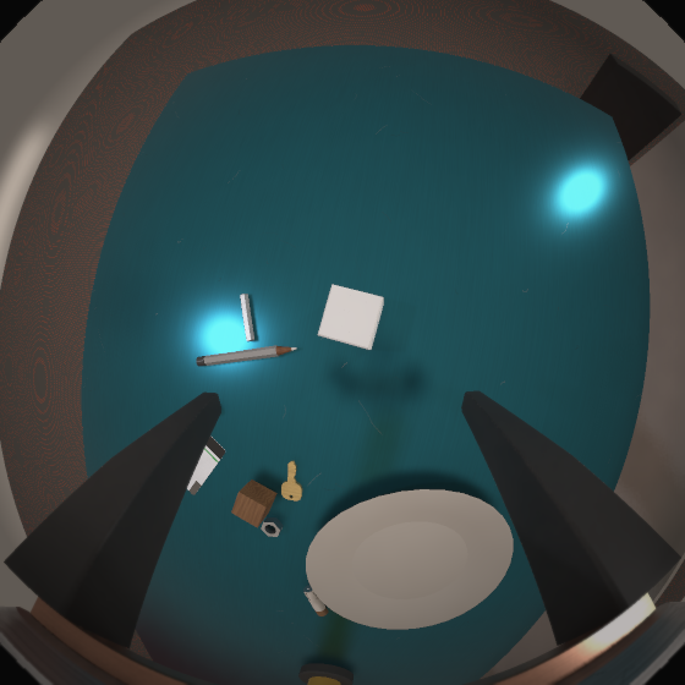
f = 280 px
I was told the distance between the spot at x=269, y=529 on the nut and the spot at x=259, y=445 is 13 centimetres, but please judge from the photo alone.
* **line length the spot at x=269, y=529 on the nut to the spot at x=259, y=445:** 10 centimetres
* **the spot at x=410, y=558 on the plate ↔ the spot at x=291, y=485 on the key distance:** 15 centimetres
